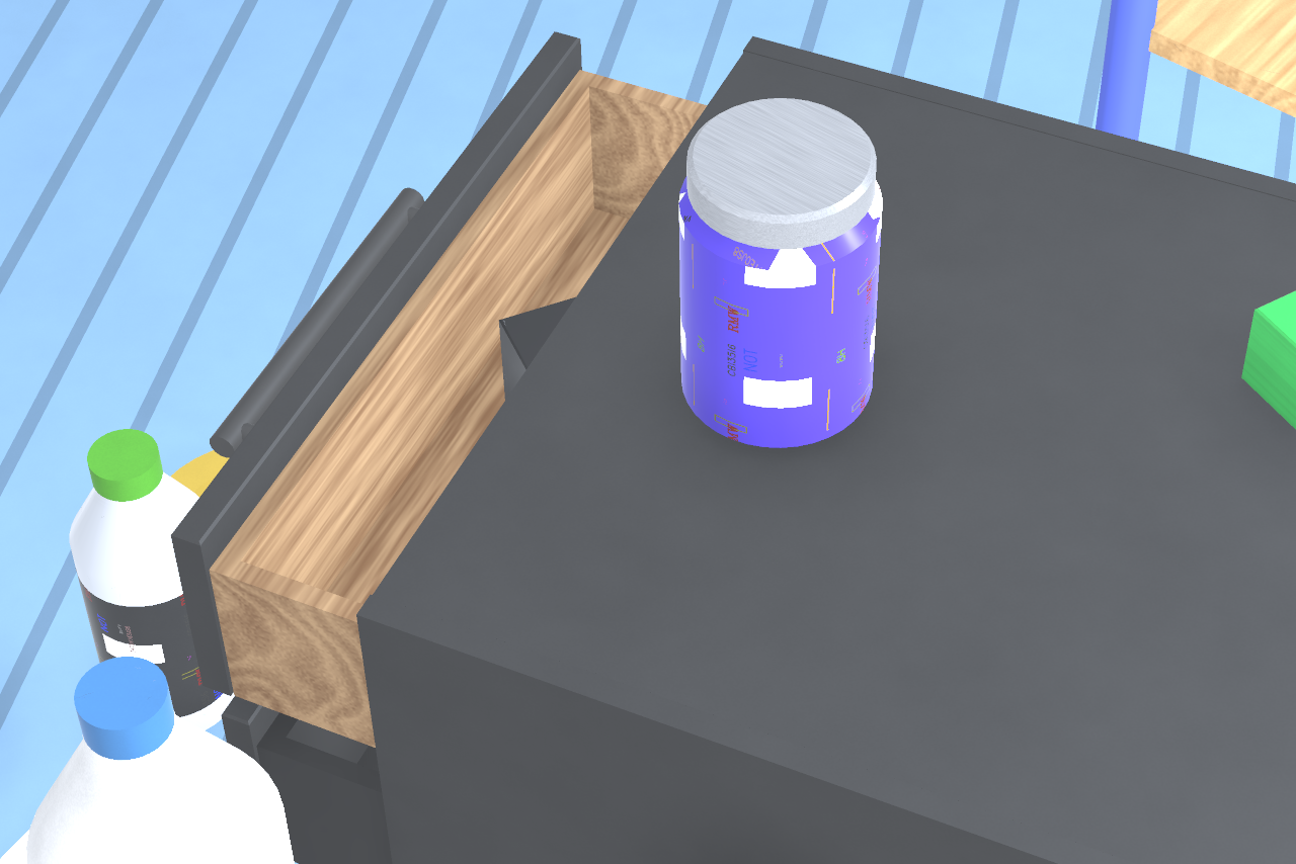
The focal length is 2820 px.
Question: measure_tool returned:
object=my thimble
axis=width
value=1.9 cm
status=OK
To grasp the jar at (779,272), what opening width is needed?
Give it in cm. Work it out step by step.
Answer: Depth ≈ 93.9 cm
Endpoints: (679, 273), (878, 273)
Span in pixels = 878 - 679 = 199 px
True span = depth × span in pixels / focal length = 93.9 × 199 / 2820 = 6.6 cm
